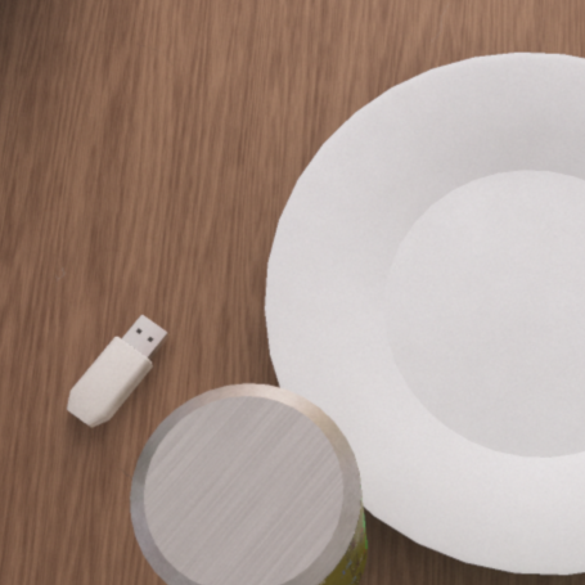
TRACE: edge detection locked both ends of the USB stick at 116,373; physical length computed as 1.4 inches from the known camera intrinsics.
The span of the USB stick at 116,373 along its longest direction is 1.4 inches.
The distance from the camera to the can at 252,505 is 7.4 inches.
